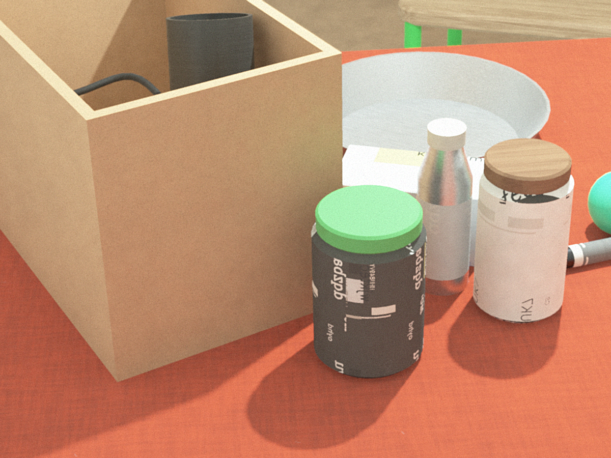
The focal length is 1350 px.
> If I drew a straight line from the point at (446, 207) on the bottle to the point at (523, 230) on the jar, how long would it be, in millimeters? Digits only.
71
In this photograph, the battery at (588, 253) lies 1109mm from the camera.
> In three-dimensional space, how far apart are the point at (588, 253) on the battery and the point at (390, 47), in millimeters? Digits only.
2078
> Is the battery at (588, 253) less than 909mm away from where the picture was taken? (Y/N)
N
